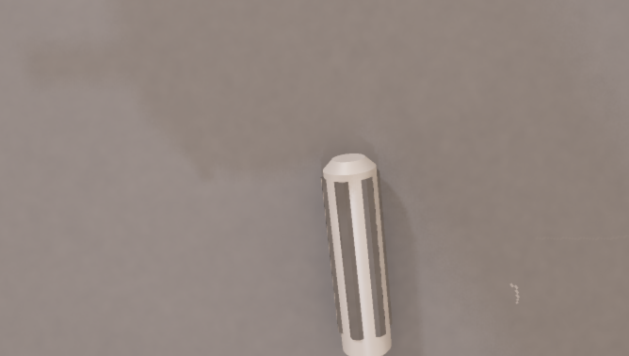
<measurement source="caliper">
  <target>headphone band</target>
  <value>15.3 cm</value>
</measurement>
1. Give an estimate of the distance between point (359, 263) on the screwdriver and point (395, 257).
about 2.1 cm
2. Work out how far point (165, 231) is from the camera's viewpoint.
about 20.9 cm
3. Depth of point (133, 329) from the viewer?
about 21.9 cm
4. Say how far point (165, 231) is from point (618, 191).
about 14.3 cm
